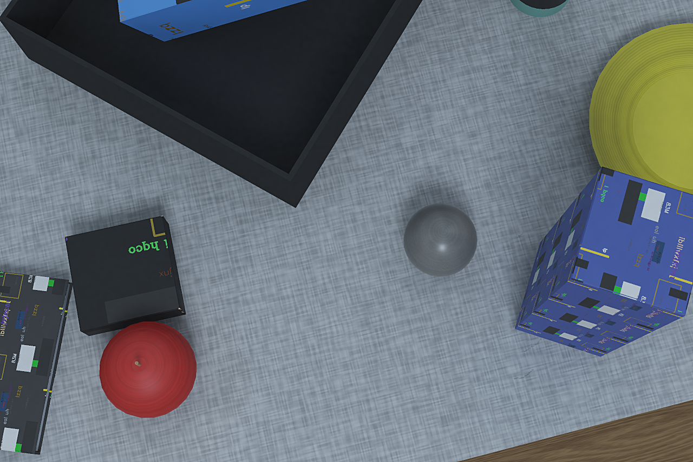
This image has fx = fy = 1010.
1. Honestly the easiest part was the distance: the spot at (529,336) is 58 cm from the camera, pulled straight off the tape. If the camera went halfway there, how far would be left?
Going by the figure you gave, it's 29 cm.
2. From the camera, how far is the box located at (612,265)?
The range from the camera to the box located at (612,265) is 43.7 cm.
